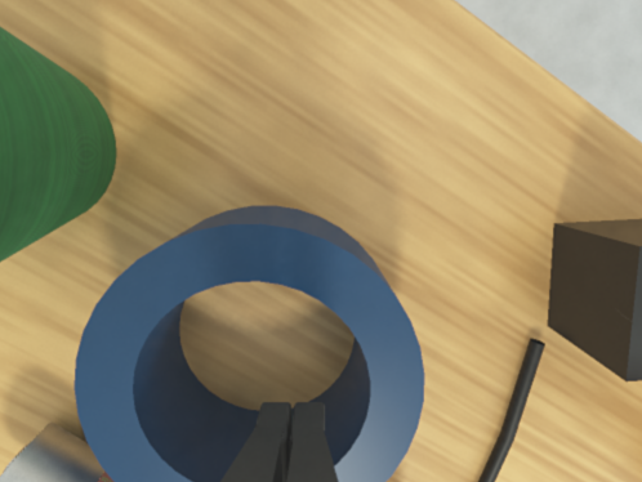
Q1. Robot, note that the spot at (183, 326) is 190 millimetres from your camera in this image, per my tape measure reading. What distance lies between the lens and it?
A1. 190 millimetres

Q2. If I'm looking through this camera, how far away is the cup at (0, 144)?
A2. approximately 92 millimetres

